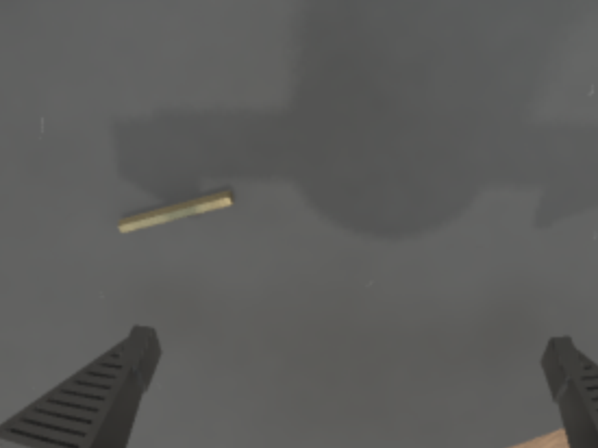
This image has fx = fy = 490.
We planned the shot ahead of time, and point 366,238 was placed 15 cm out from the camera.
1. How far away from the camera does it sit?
15 cm.
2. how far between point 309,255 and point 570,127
Approximately 8.9 cm.
